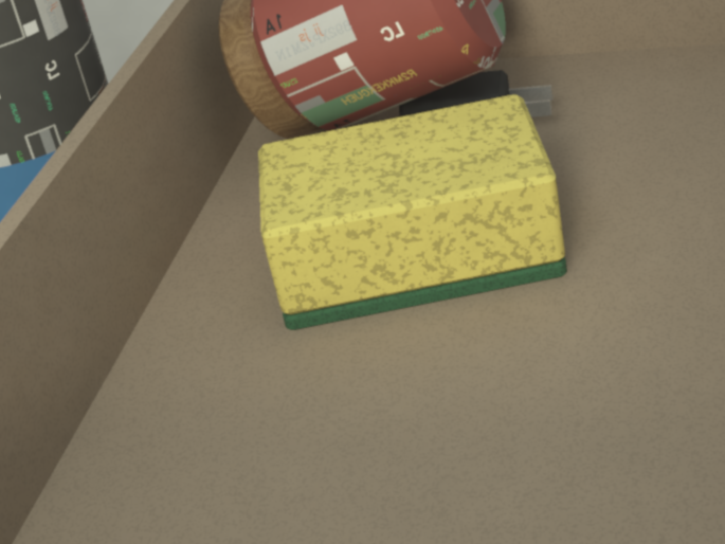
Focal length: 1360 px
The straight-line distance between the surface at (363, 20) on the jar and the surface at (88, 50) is 4.4 in.
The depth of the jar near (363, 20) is 19.3 in.
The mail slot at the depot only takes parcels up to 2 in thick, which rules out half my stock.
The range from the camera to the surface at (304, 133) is 21.4 in.
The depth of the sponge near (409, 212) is 17.2 in.
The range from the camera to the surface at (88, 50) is 20.7 in.
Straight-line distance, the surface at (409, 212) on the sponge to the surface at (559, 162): 4.1 in.
